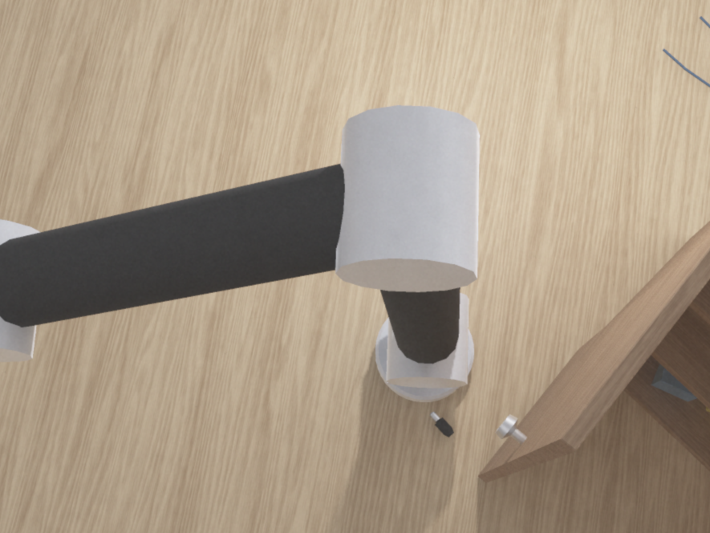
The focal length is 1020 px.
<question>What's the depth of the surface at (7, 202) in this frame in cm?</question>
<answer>144.1</answer>
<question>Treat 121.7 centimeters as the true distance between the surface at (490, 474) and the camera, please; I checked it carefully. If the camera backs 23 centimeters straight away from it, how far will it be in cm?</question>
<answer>144.7</answer>
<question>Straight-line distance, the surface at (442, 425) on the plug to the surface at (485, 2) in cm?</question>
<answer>62.4</answer>
